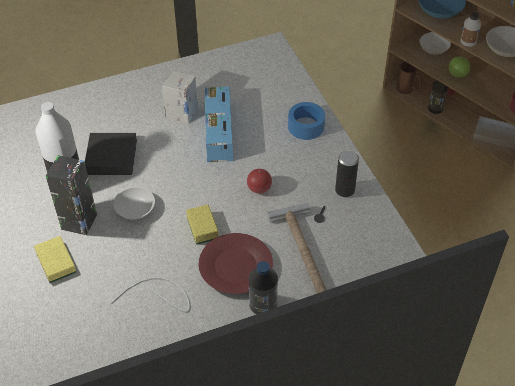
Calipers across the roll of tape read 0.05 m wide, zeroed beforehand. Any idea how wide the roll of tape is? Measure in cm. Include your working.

Real size ≈ 5.0 cm (your figure)
There's nothing to calculate: the width is 5.0 cm.
